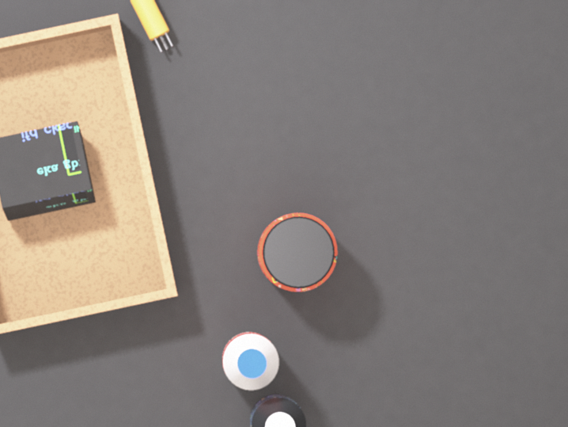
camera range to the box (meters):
4.01
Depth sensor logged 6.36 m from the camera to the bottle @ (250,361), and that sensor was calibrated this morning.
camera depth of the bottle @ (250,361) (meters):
6.36
